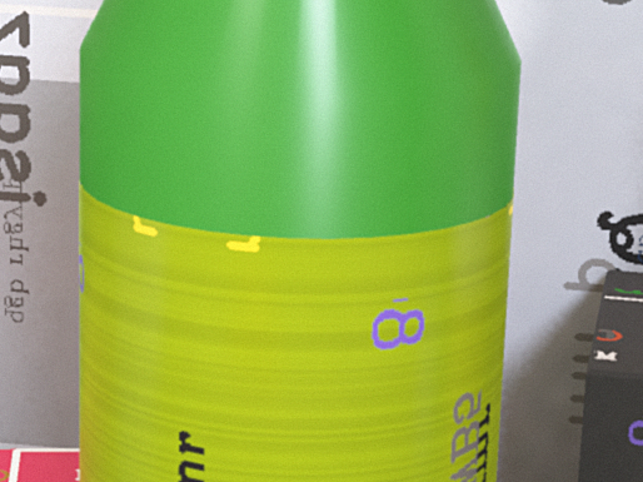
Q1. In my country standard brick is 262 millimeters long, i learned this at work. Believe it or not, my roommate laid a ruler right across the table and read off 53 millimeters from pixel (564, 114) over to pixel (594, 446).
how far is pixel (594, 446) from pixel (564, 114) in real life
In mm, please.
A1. According to the information above, 53 millimeters.

